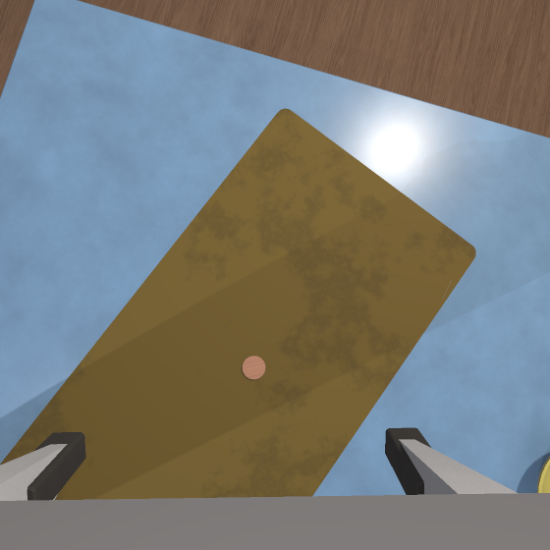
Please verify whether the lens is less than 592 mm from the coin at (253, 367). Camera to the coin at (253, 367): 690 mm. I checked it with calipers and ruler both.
nope

